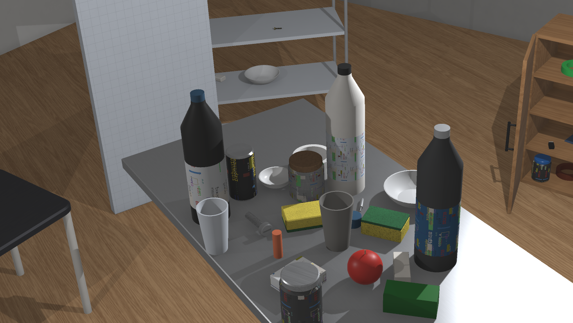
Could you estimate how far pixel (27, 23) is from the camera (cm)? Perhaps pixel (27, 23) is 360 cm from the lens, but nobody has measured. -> Looks like 510cm.
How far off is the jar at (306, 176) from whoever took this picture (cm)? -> It's 193cm away.
